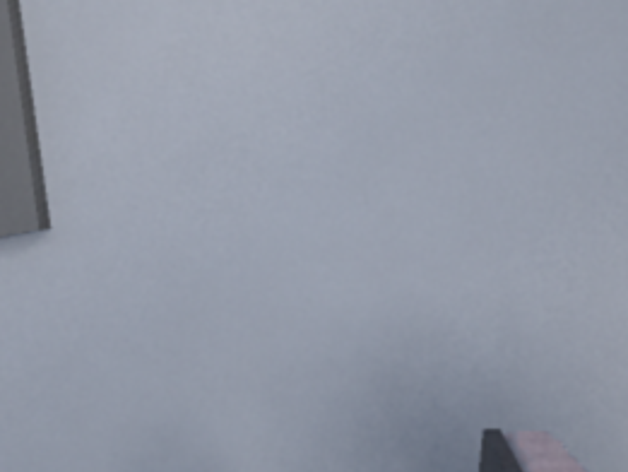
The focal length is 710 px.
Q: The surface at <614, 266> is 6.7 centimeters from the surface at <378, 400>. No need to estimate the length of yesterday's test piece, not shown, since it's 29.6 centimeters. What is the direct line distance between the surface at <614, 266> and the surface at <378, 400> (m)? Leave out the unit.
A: 0.067
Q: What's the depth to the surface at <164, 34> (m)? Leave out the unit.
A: 0.199
